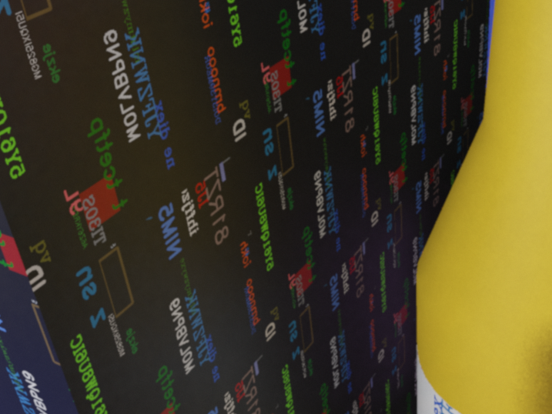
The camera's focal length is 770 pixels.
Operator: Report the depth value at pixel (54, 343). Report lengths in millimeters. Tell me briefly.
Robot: Maybe 130mm.
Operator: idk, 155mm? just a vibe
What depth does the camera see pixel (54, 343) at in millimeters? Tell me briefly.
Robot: Depth: 130mm.
